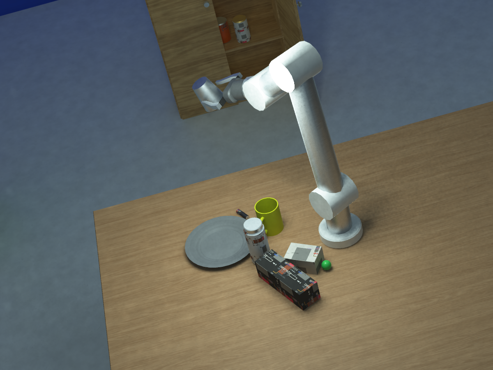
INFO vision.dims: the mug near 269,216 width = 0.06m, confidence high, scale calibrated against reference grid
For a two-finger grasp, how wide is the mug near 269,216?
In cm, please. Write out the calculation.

Real size ≈ 6.0 cm (given)
No estimate is needed, so the answer is 6.0 cm.
